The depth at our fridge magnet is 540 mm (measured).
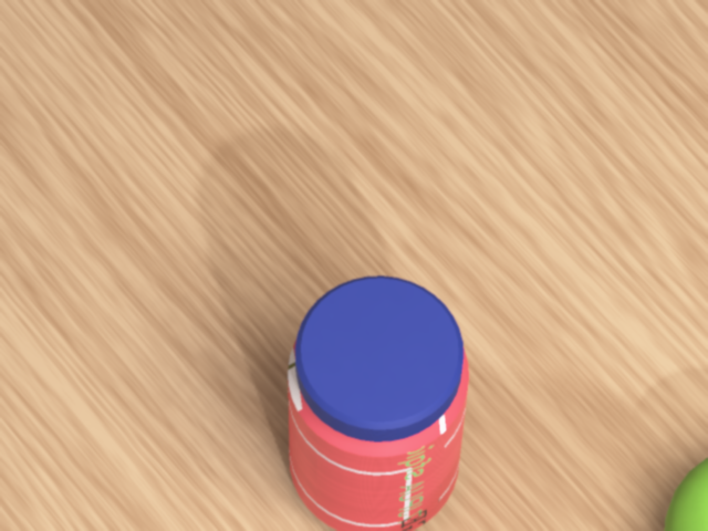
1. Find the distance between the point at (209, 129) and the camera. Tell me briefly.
I'd estimate 1217 mm.
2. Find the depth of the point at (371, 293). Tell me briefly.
Its depth is about 1072 mm.
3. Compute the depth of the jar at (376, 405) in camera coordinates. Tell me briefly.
Roughly 1053 mm.
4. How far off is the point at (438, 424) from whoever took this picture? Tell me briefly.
1070 mm.
